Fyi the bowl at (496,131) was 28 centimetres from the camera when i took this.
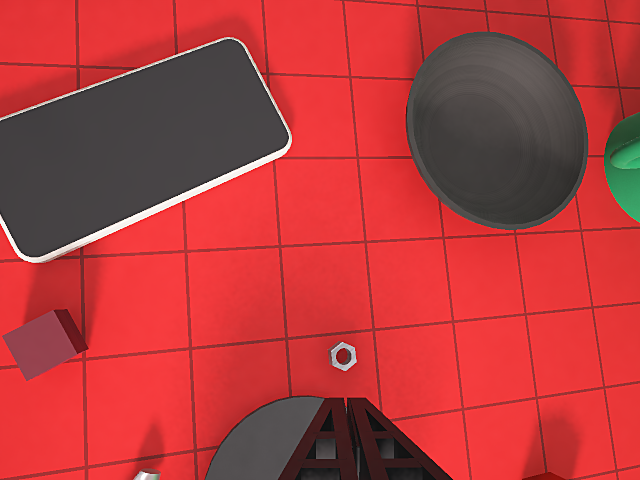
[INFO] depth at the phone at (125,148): 22 centimetres
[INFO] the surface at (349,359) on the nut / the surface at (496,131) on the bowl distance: 16.3 centimetres
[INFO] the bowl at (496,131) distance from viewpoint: 28 centimetres
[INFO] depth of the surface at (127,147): 22 centimetres
